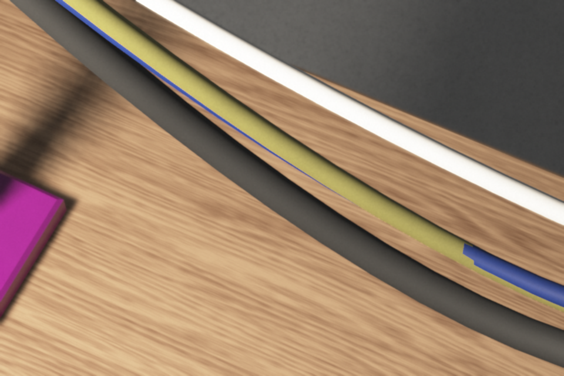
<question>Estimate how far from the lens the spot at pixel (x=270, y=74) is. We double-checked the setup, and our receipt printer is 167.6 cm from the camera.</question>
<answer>Approximately 54.4 cm.</answer>
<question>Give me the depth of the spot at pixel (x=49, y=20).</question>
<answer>Roughly 58.2 cm from the viewpoint.</answer>
